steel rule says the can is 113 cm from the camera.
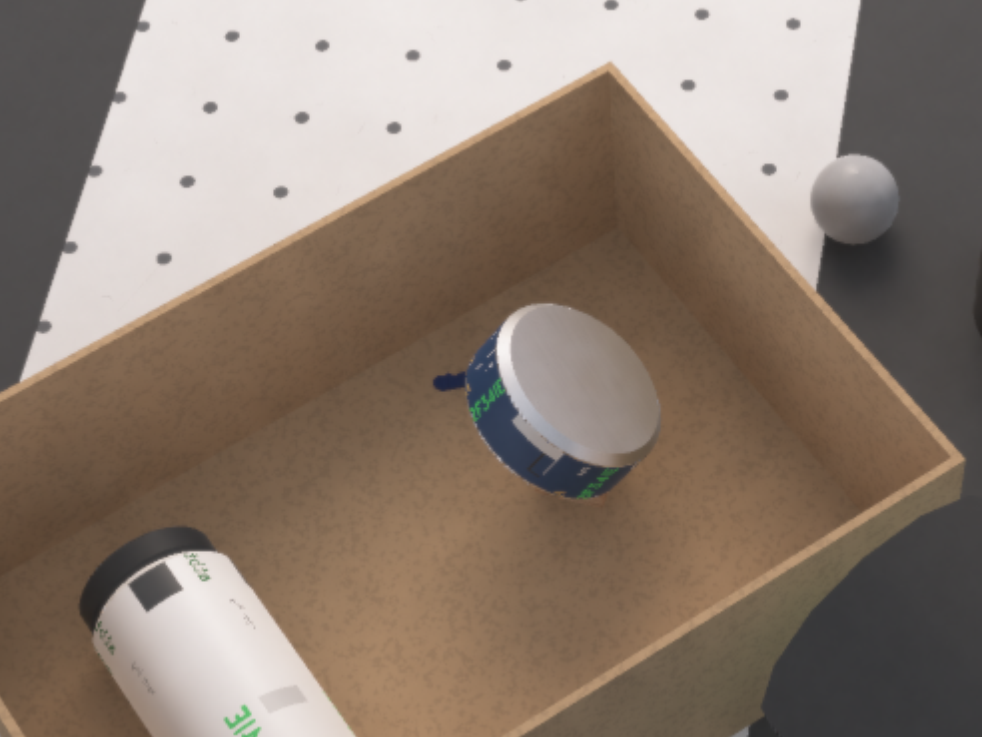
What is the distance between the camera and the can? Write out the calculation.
Depth ≈ 113.0 cm (from the question)
There's nothing to calculate: the depth is 113.0 cm.
